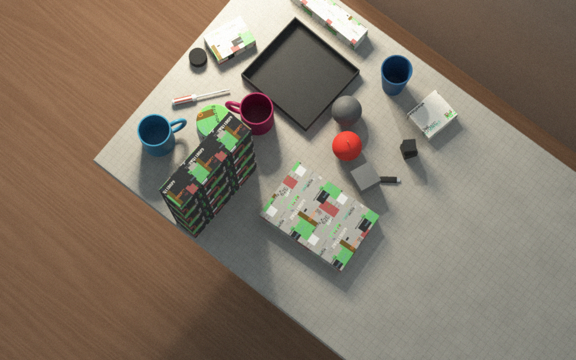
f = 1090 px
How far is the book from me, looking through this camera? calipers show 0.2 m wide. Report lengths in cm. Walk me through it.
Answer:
Real size ~ 20.0 cm (given)
Edge pixels: (299, 244), (338, 188)
Size in the image = sqrt((338 - 299)**2 + (244 - 188)**2) = 68 px
Depth = focal length * real size / size in the image = 1090 * 20.0 / 68 = 320.6 cm
